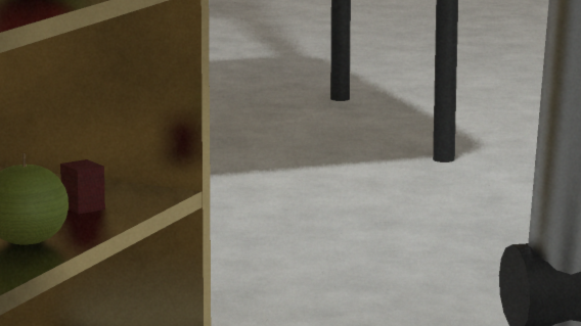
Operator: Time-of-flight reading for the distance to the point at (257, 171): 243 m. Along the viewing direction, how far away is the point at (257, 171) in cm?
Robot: 243 m can't be right. It looks like about 243cm.
